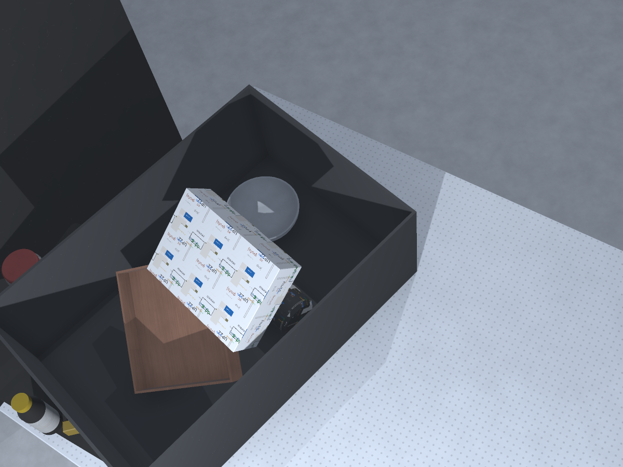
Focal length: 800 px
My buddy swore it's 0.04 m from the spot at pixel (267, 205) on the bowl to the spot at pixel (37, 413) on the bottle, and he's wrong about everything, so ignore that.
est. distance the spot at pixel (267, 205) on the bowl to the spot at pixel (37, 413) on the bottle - 0.56 m
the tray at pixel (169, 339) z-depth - 1.39 m
